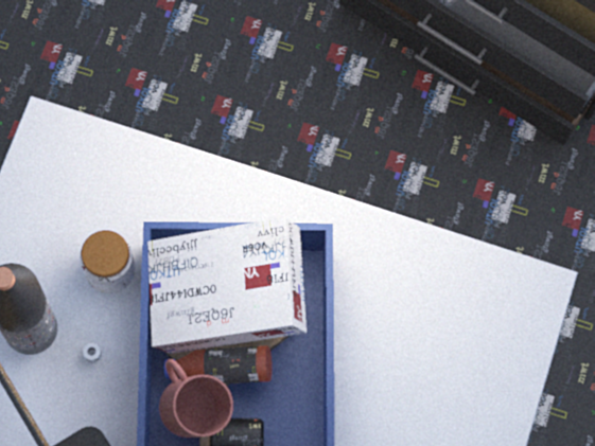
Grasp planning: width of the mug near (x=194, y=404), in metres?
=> About 0.11 m.
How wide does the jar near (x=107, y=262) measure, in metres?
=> About 0.08 m.
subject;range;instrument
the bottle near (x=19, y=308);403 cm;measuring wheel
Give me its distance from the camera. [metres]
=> 4.03 m.
